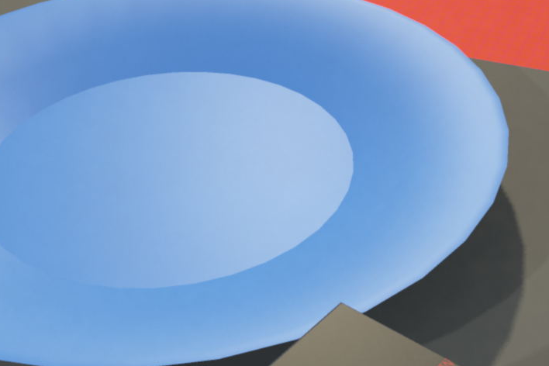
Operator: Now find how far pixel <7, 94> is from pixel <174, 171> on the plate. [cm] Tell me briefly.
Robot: I get 6.8cm.
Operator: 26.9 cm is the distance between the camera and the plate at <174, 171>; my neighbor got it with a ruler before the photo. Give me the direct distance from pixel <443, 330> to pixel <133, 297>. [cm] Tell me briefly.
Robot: It comes to 7.2cm.
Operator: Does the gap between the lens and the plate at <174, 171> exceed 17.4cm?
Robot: Yes
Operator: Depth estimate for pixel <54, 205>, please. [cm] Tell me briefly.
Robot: It's 25.8cm away.
